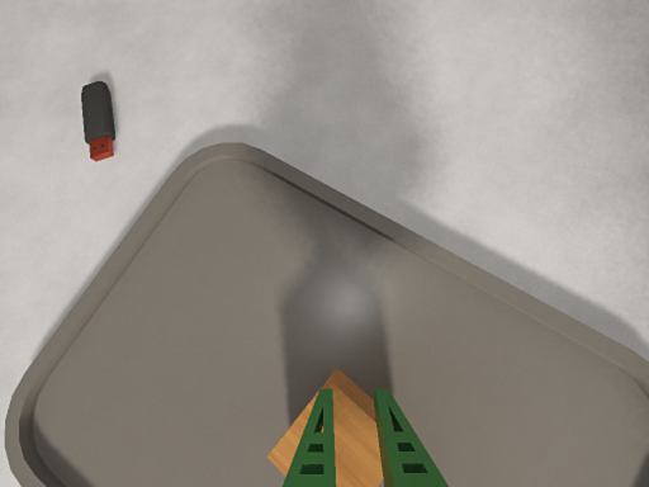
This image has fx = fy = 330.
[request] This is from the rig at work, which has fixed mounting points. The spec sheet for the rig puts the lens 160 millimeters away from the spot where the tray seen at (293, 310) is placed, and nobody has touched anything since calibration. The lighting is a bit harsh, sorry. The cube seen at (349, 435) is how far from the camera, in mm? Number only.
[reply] 114
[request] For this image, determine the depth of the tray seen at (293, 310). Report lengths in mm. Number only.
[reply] 160
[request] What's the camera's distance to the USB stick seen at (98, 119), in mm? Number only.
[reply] 196
